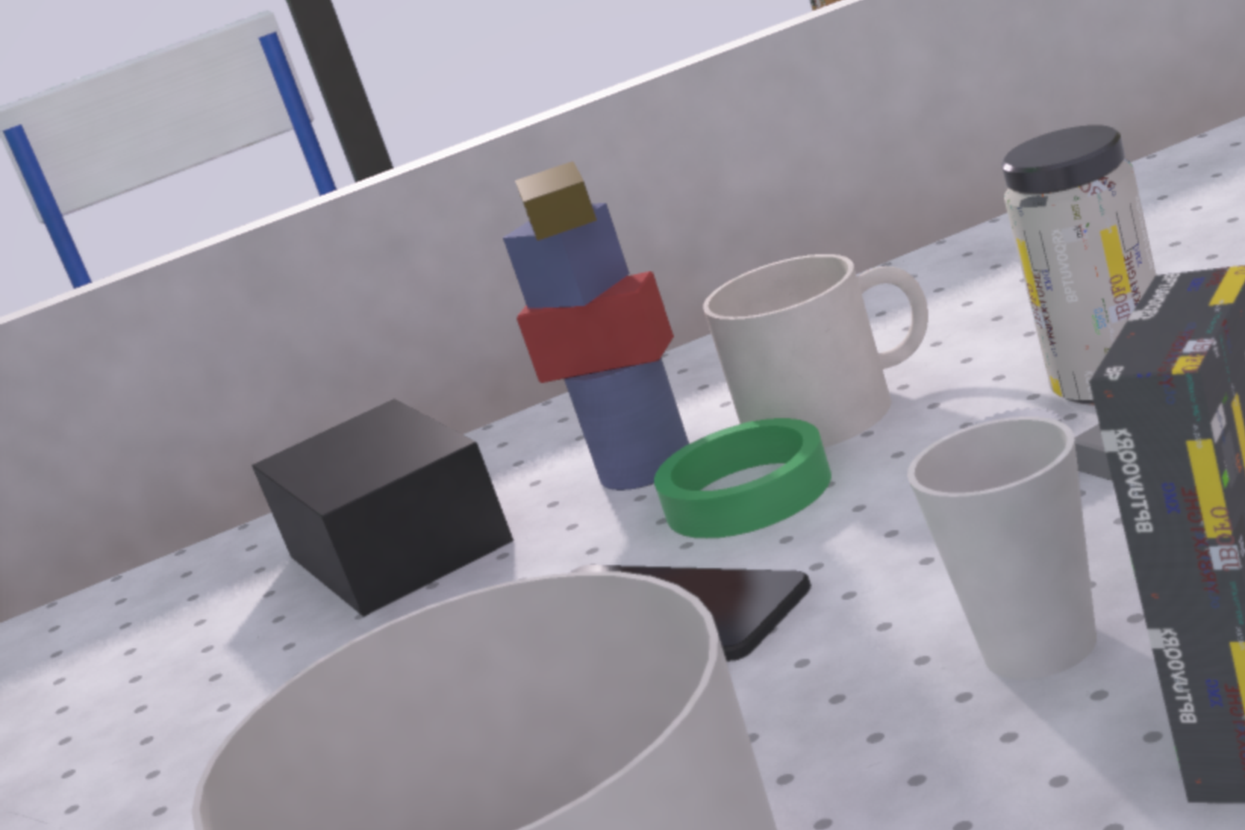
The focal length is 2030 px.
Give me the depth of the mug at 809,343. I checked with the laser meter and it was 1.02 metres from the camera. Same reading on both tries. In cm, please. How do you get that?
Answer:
Distance ≈ 102.0 cm, as given
So the depth is 102.0 cm.
